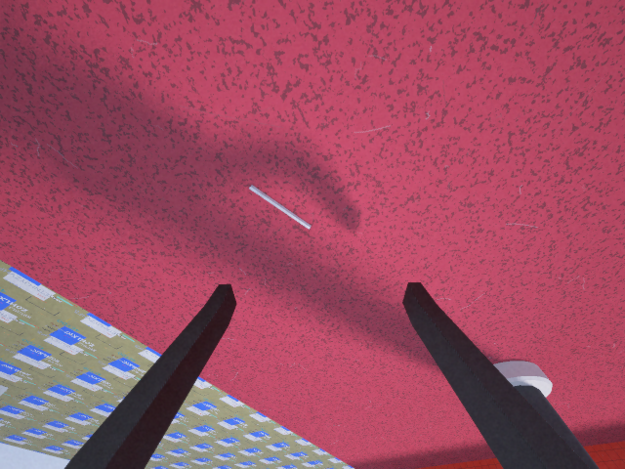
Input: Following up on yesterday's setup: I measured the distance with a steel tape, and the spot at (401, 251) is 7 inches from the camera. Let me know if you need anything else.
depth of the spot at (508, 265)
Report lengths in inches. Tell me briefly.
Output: 7.3 inches from the camera.
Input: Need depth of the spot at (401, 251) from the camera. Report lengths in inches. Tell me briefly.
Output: The answer is 7 inches.
